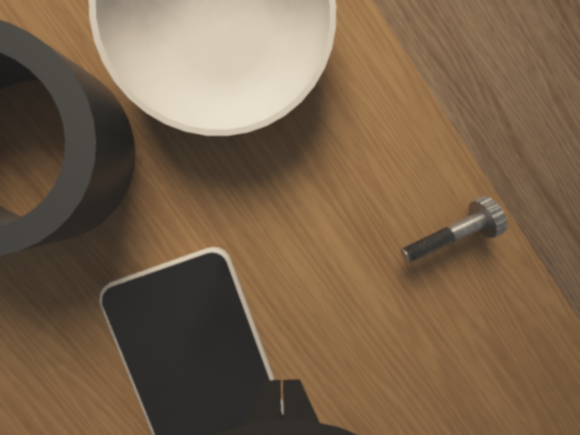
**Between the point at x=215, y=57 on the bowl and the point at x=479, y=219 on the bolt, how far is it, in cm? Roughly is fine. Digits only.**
17

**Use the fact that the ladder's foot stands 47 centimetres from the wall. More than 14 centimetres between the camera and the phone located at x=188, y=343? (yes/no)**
Yes

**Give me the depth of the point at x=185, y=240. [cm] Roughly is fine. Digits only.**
21

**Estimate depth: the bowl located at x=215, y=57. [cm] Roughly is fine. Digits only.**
20

